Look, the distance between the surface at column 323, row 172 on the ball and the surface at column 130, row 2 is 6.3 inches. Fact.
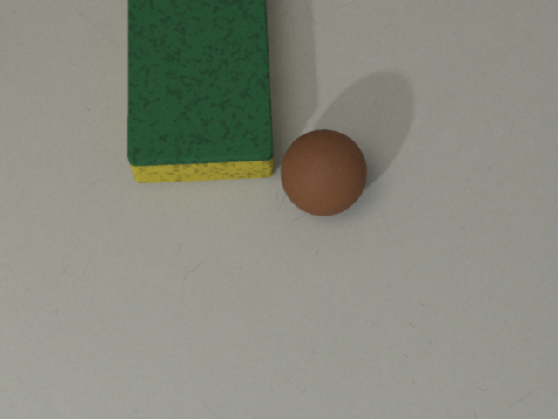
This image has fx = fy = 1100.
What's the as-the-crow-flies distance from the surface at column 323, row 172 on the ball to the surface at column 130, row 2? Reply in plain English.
No need to estimate: it's 6.3 inches.
